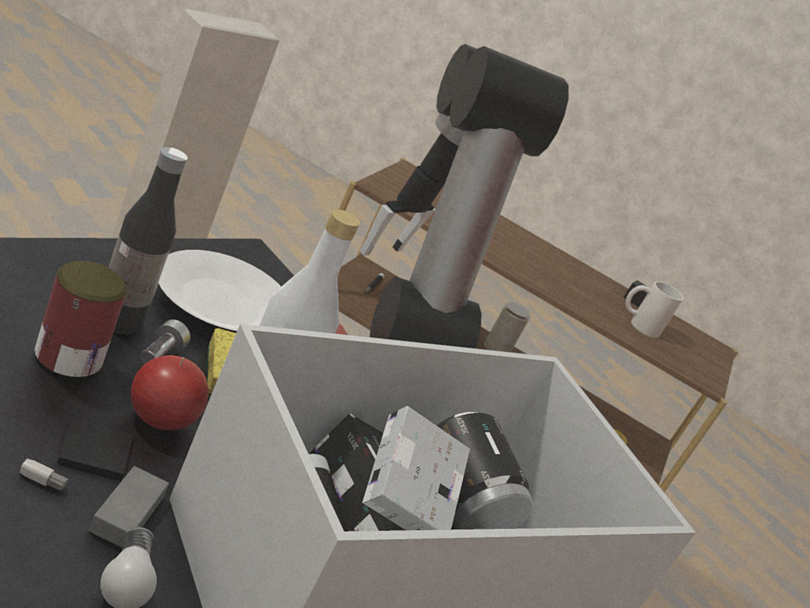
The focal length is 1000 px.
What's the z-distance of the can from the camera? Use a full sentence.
The range from the camera to the can is 41.4 inches.
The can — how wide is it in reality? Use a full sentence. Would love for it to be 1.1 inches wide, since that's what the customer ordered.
Measured across, the can comes to 2.9 inches.
